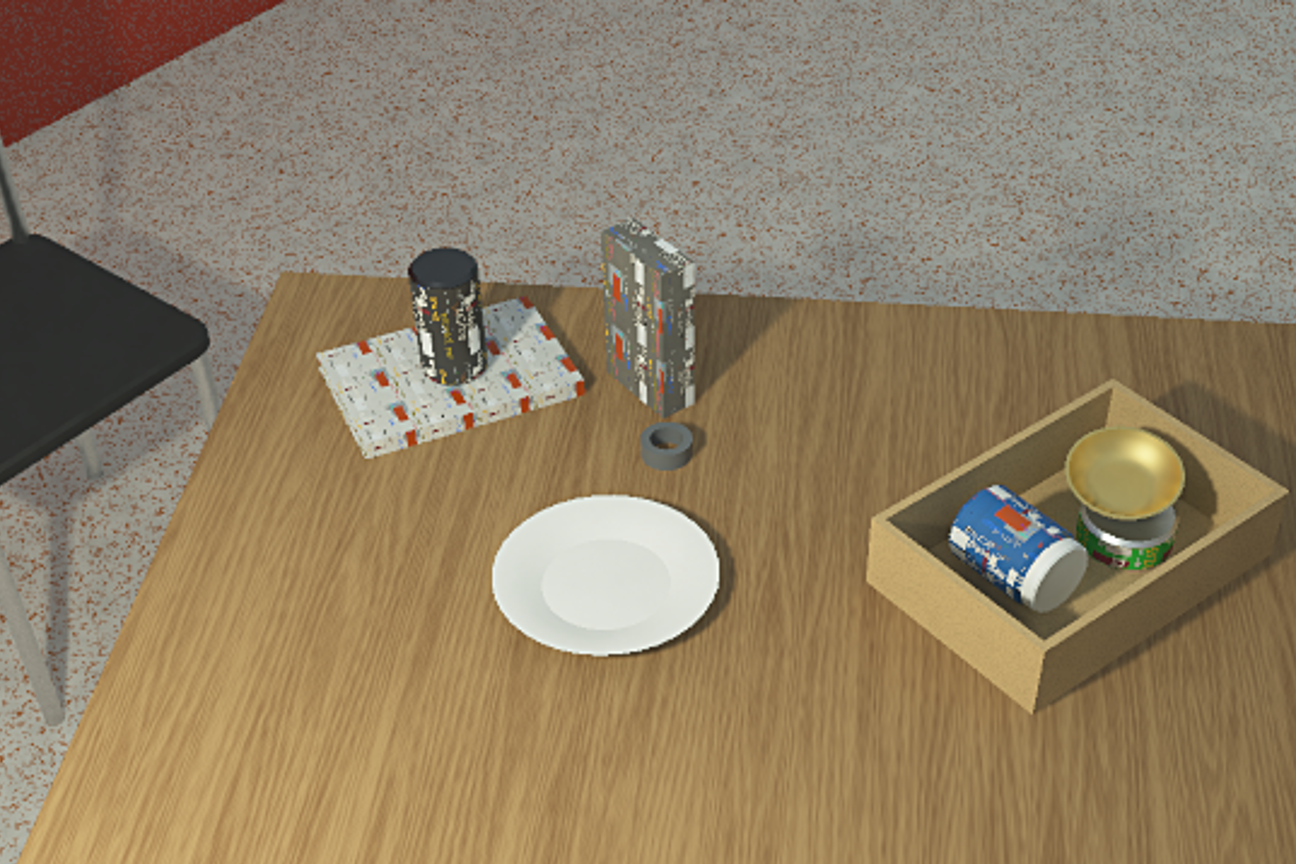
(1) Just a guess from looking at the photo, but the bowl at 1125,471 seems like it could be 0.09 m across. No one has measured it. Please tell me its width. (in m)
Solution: The span of the bowl at 1125,471 from edge to edge is 0.1 m.
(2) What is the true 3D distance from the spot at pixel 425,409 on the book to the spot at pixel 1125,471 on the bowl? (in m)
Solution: Measured point to point, the spot at pixel 425,409 on the book and the spot at pixel 1125,471 on the bowl are 0.66 m apart.
